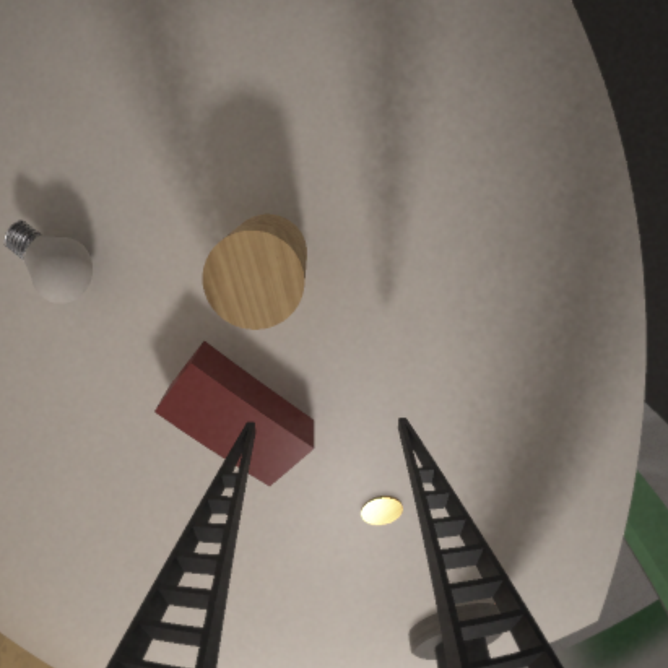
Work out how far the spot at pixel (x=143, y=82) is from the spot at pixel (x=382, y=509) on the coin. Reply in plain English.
Just about 23.9 cm.
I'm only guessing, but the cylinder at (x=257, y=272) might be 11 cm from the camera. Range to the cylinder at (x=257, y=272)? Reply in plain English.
The depth is 11.5 cm.
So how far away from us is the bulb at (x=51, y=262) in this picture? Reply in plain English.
Depth: 12.4 cm.
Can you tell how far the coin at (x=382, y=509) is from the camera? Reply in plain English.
Its depth is about 21.1 cm.
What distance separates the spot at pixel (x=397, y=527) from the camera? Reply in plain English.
It's 22.2 cm away.
